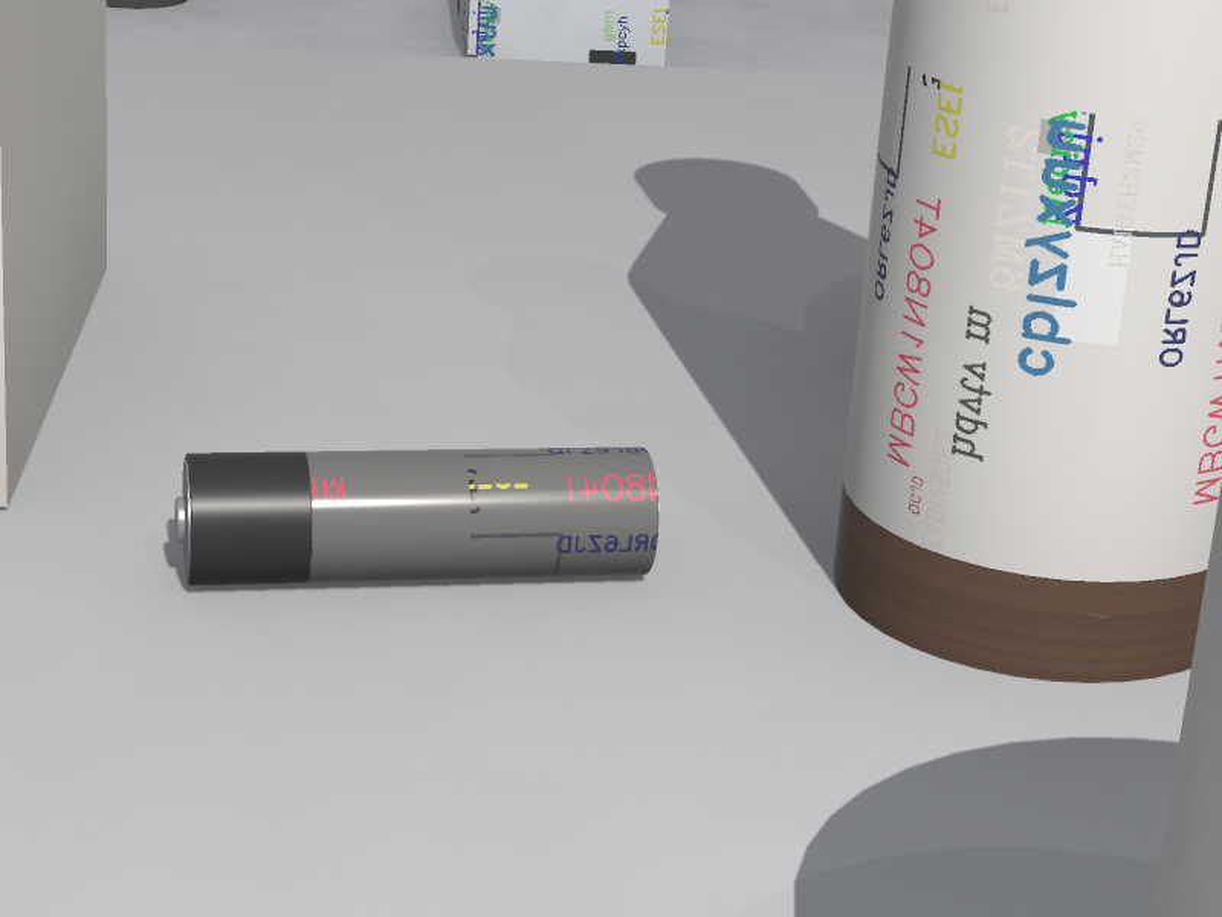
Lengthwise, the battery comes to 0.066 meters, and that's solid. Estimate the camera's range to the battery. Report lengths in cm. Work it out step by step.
True span ≈ 6.6 cm (your figure)
Endpoints: (174, 519), (657, 512)
Apparent span = √((657 - 174)² + (519 - 512)²) = 483 px
Focal length ≈ 2670 px
Depth = focal length × true span / apparent span = 2670 × 6.6 / 483 = 36.5 cm
